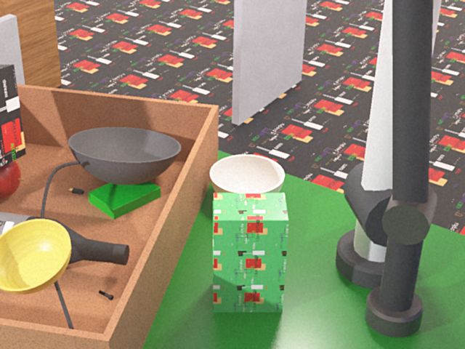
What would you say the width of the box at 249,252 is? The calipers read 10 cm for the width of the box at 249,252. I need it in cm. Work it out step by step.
Real size = 10.0 cm, as given
No estimate is needed, so the answer is 10.0 cm.
